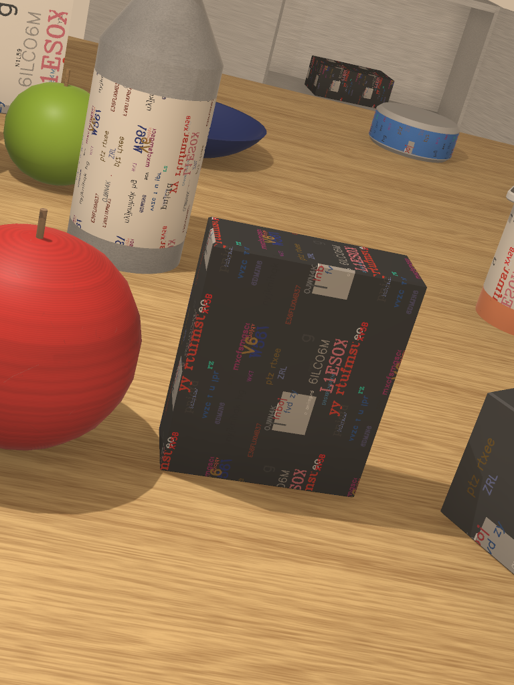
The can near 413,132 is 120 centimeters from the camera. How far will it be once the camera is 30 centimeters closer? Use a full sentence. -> It works out to 90 centimeters.
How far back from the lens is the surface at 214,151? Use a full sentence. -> The scene depth at the surface at 214,151 is 94.3 centimeters.
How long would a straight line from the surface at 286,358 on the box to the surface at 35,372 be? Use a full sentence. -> The Euclidean distance from the surface at 286,358 on the box to the surface at 35,372 measures 11.6 centimeters.
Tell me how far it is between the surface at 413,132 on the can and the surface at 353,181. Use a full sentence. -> The Euclidean distance from the surface at 413,132 on the can to the surface at 353,181 measures 19.7 centimeters.
